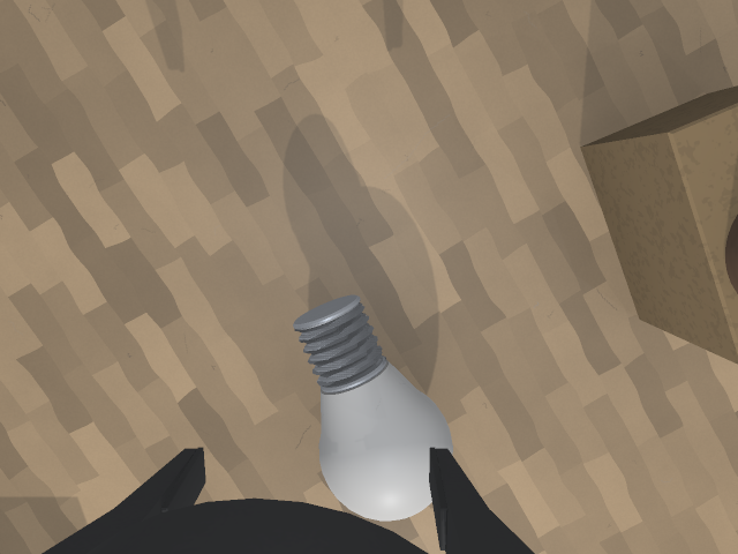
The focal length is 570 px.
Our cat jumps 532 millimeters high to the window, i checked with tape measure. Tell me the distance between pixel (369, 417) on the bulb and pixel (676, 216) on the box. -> 112 millimeters.
